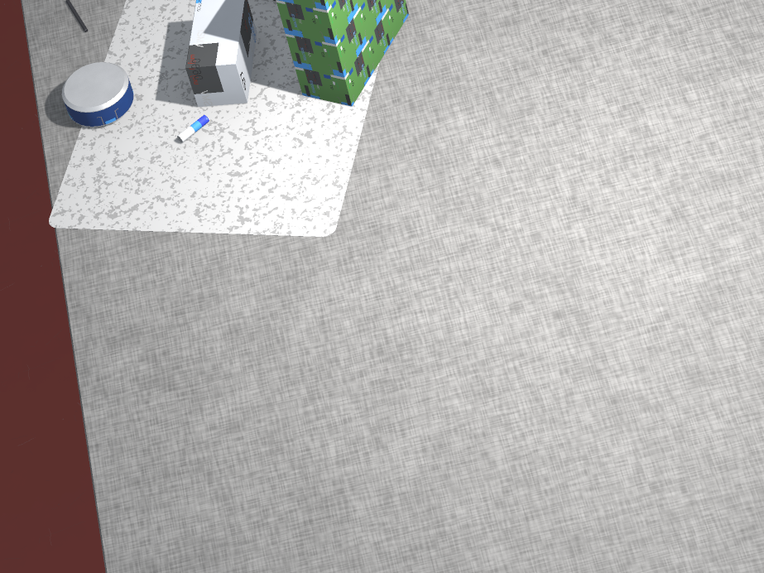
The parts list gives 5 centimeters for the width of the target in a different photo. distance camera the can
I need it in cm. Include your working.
Real size ~ 8.3 cm
Opposite edges: (66, 105), (130, 83)
Size in the image = sqrt((130 - 66)**2 + (105 - 83)**2) = 68 px
Focal length ~ 2550 px
Depth = focal length * real size / size in the image = 2550 * 8.3 / 68 = 311.2 cm
